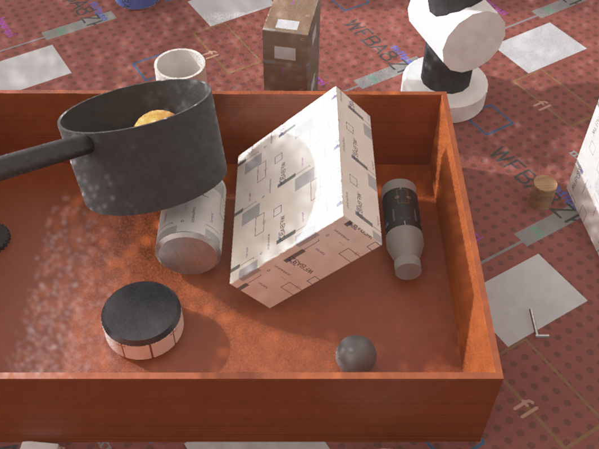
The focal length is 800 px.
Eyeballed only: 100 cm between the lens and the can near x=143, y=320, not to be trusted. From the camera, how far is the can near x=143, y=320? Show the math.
Physical size ≈ 8.3 cm
Opposite edges: (103, 330), (181, 310)
Apparent size = √((181 - 103)² + (330 - 310)²) = 81 px
Depth = focal length · physical size / apparent size = 800 · 8.3 / 81 = 82.0 cm
